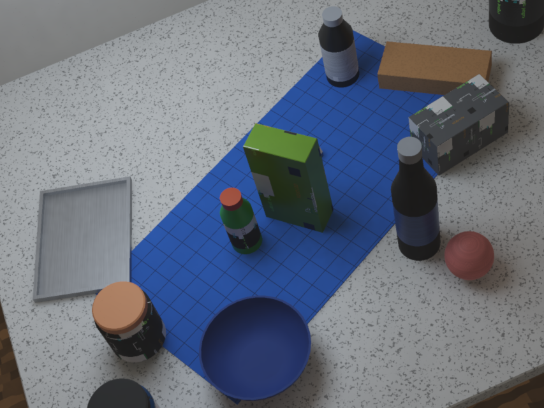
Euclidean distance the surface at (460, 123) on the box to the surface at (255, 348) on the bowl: 0.43 metres.
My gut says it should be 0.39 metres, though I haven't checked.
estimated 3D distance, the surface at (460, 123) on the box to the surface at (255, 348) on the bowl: 0.43 metres.
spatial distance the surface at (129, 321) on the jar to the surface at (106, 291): 0.06 metres.
